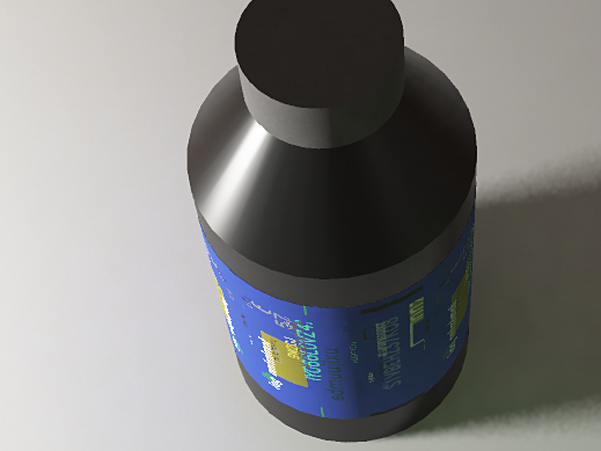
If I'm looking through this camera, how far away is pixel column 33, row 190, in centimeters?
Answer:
39.8 cm
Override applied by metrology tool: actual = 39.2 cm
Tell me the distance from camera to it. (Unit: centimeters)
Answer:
39.2 cm
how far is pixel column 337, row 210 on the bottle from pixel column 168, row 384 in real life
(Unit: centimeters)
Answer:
10.6 cm
